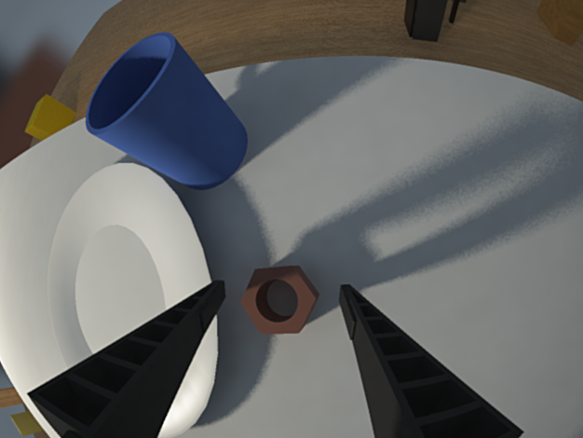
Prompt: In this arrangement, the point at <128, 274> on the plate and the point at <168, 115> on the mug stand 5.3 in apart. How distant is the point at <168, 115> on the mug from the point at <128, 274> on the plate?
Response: 5.3 in

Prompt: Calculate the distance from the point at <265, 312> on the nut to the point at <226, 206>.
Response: roughly 2.8 in

